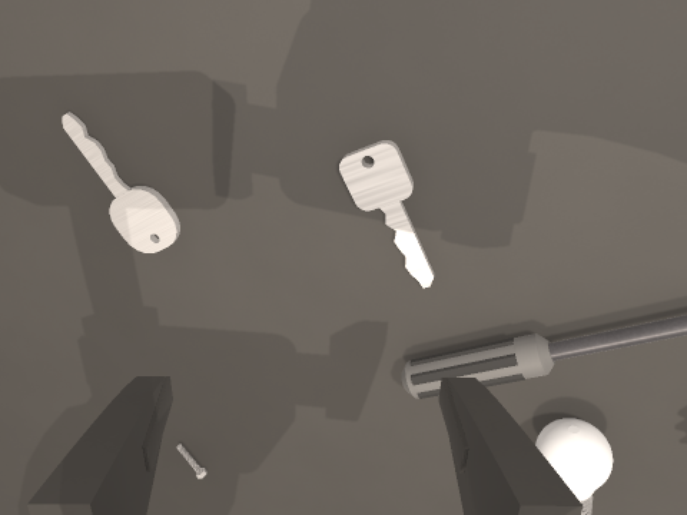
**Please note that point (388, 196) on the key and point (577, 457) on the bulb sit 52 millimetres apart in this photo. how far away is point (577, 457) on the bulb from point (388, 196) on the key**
From what you told me, 52 millimetres.

